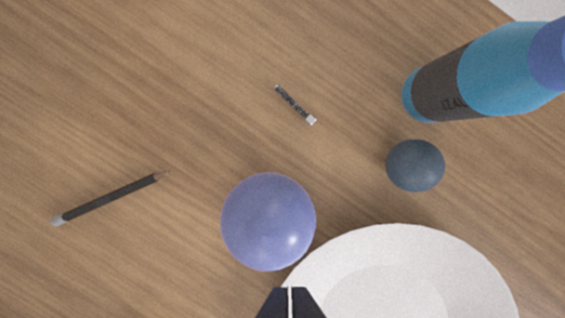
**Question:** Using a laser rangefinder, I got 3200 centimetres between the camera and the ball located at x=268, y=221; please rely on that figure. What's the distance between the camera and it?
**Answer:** That 3200 centimetres doesn't fit this picture. I'd estimate 14.3 centimetres.

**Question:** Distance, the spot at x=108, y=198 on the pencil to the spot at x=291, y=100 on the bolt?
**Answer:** Around 16.9 centimetres

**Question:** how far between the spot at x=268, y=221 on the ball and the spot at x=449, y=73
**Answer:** Around 13.4 centimetres

